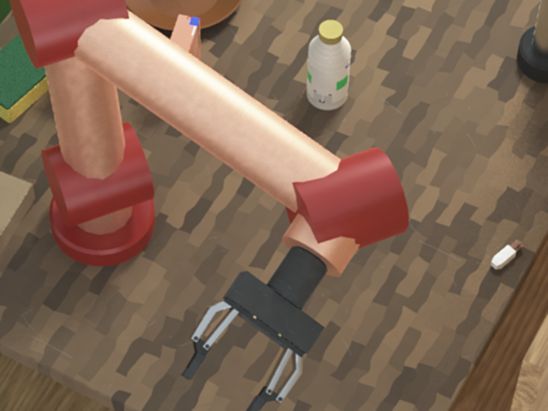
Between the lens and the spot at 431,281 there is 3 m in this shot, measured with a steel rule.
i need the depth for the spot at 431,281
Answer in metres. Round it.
From what you told me, 3 m.
